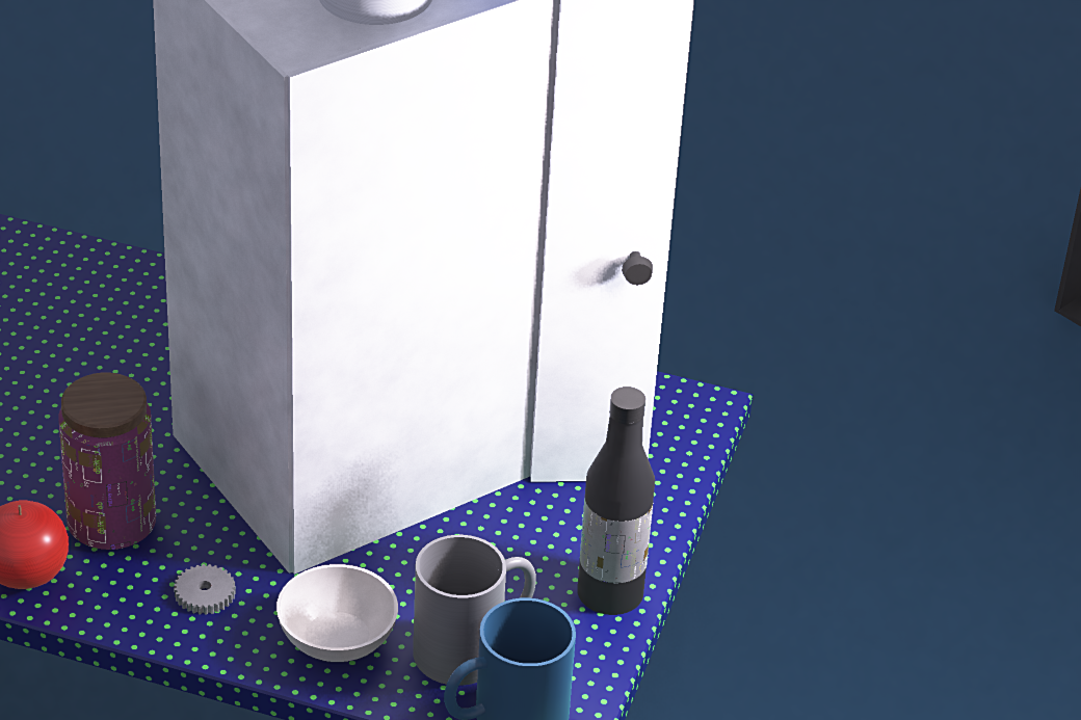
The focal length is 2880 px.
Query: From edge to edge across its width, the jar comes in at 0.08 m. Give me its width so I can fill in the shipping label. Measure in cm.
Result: 8
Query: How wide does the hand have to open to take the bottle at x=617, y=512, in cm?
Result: 6
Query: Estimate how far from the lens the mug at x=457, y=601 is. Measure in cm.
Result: 245
